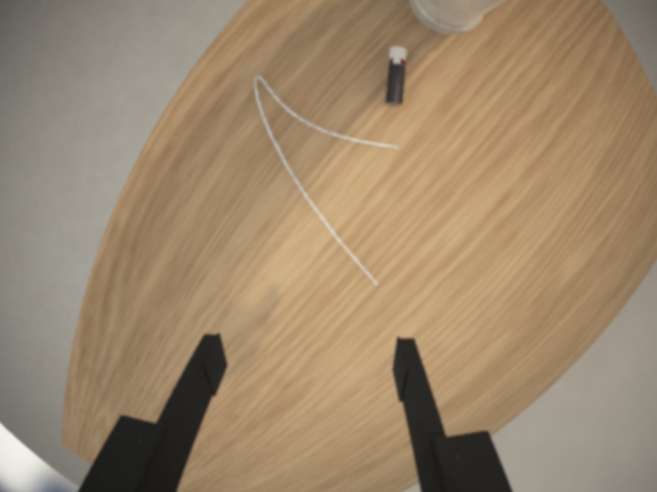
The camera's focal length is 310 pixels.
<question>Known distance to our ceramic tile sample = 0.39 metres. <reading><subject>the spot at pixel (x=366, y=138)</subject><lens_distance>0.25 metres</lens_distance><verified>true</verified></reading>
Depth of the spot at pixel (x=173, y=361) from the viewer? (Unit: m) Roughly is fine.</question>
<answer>0.33 metres</answer>
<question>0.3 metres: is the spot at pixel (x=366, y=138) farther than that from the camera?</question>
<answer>No</answer>
